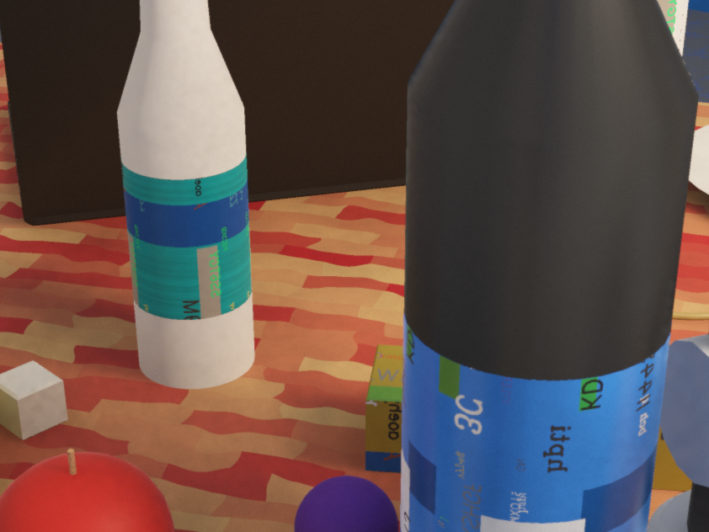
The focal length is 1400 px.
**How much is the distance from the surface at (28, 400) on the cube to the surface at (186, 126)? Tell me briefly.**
Estimated: 149 millimetres.

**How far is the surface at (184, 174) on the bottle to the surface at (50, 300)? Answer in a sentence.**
It comes to 177 millimetres.

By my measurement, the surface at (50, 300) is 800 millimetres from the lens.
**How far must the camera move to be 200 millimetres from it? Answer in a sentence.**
It works out to 600 millimetres.

